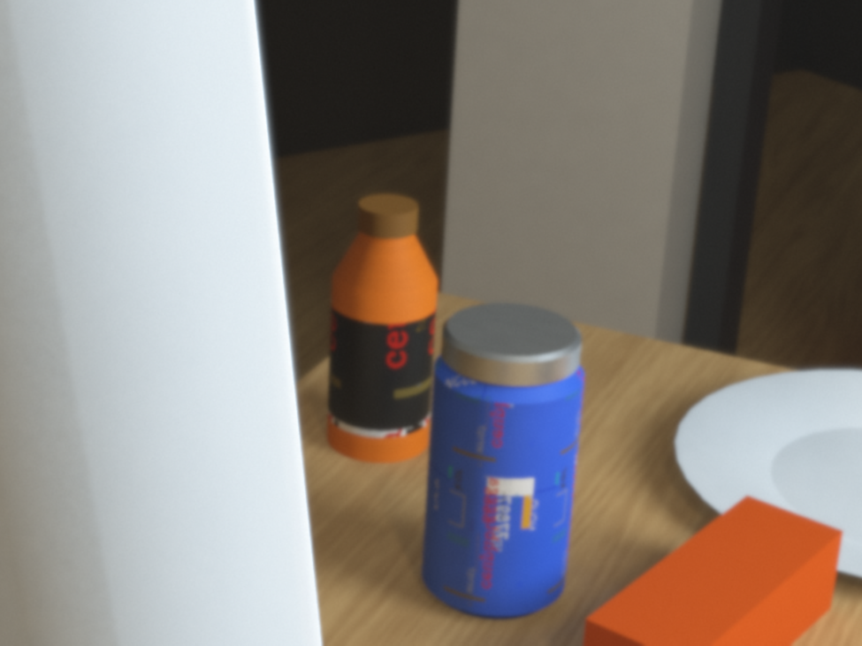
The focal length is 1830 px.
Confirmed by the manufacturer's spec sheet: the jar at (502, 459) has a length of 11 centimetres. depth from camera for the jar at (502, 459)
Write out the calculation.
Real span = 11.0 cm (given)
Endpoints: (494, 618), (513, 303)
Apparent span = sqrt((513 - 494)**2 + (618 - 303)**2) = 316 px
Depth = focal length * real span / apparent span = 1830 * 11.0 / 316 = 63.7 cm
